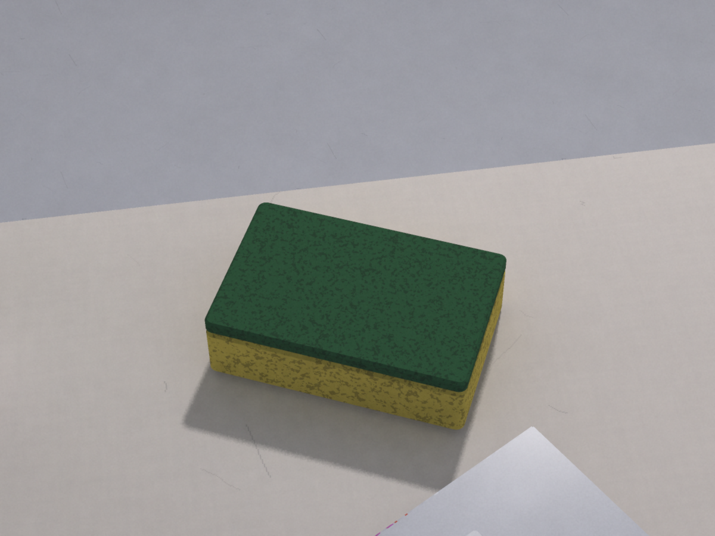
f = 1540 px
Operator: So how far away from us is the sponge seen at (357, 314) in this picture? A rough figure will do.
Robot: 60 centimeters
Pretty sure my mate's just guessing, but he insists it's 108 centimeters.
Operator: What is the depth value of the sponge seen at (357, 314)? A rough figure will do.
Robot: 60 centimeters
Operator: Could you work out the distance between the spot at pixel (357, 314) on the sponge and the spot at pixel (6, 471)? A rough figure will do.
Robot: 15 centimeters
